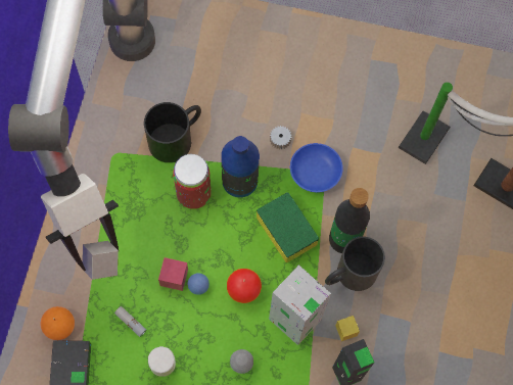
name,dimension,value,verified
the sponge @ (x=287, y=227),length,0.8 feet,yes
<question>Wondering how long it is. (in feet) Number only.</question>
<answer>0.8</answer>
